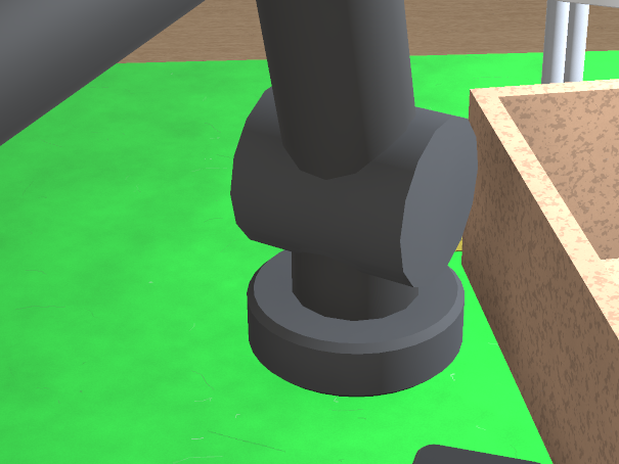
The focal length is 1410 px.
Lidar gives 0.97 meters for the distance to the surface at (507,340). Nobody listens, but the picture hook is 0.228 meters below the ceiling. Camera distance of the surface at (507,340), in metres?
0.97

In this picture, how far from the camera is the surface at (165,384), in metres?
0.961

